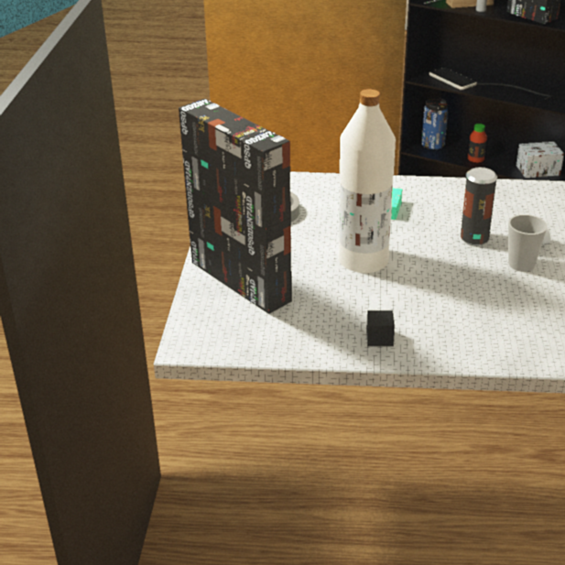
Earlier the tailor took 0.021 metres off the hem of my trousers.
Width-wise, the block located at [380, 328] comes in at 0.04 metres.
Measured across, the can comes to 0.05 metres.
